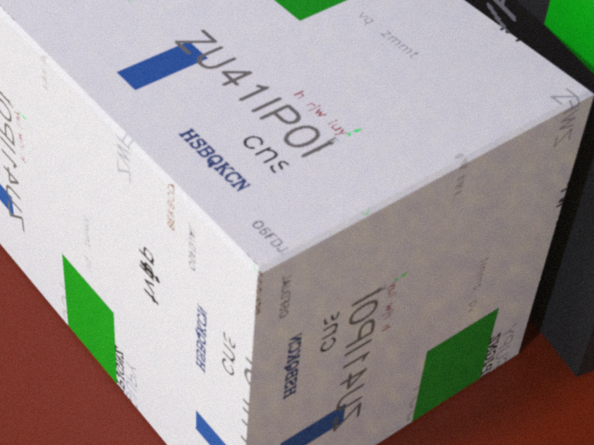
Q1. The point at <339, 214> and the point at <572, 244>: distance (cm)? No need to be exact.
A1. Approximately 8 centimetres

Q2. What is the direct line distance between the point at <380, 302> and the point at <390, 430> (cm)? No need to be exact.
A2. Approximately 5 centimetres

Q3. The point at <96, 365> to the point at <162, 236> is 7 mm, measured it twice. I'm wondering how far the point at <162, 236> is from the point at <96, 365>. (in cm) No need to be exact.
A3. It looks closer to 7 centimetres, so I'd double-check that 7 mm.

